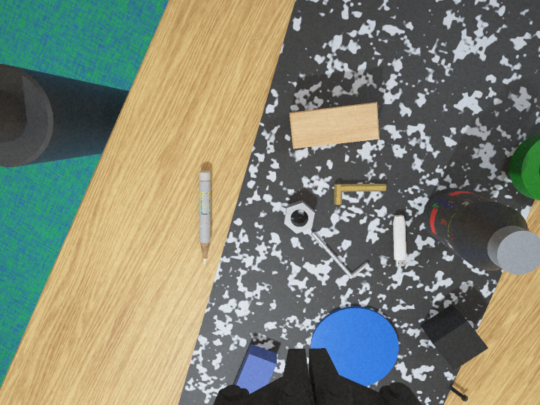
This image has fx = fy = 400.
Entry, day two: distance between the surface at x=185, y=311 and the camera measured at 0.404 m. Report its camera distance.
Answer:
0.404 m.
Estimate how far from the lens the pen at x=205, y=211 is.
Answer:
0.372 m.
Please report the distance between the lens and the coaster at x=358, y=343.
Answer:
0.395 m.
